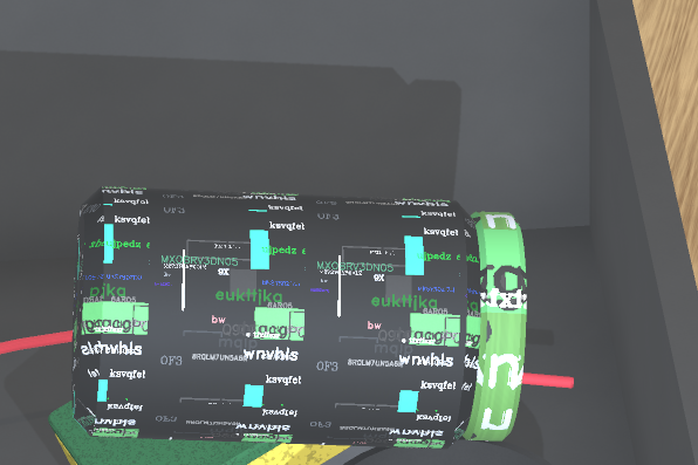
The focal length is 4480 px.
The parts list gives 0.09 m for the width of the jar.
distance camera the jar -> 1.59 m
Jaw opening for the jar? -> 0.09 m
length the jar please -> 0.16 m
